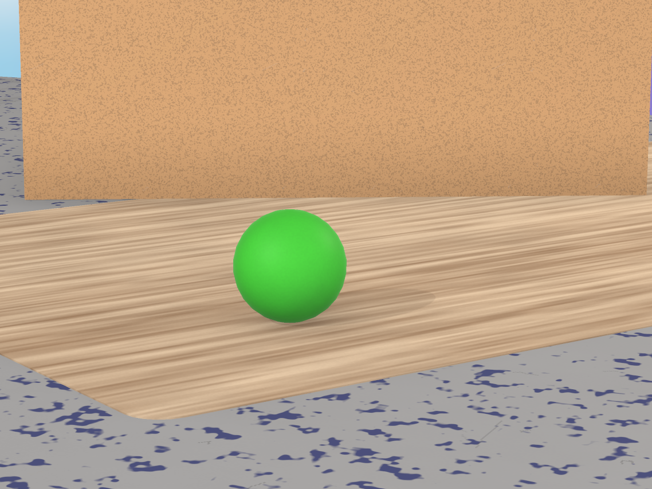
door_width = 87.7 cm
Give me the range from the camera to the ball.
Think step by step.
Real size ≈ 3.9 cm
Endpoints: (233, 265), (346, 265)
Size in pixels = 346 − 233 = 113 px
Focal length ≈ 1850 px
Distance = focal length × real size / size in pixels = 1850 × 3.9 / 113 = 63.8 cm
